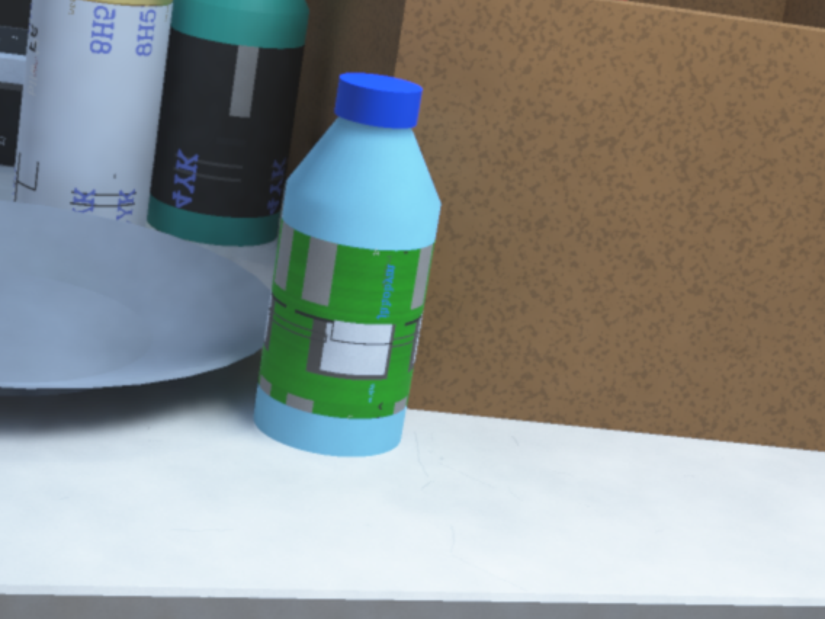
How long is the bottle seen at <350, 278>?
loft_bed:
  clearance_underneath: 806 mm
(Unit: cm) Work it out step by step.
Distance ≈ 64.3 cm
Edges: (320, 454), (383, 75)
Size in the image = √((383 − 320)² + (454 − 75)²) = 384 px
Focal length ≈ 1780 px
Physical size = distance × size in the image / focal length = 64.3 × 384 / 1780 = 13.9 cm
